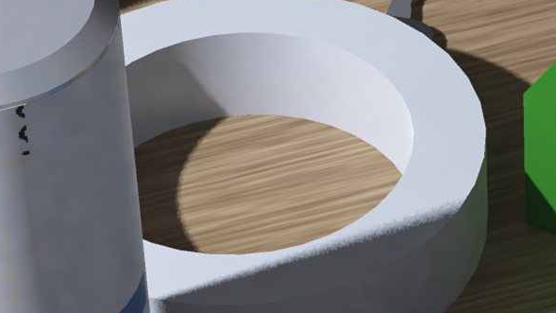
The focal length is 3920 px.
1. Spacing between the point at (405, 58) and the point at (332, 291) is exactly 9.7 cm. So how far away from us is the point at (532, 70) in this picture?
113 cm
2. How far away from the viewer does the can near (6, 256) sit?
90.1 cm
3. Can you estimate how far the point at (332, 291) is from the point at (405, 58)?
9.7 cm
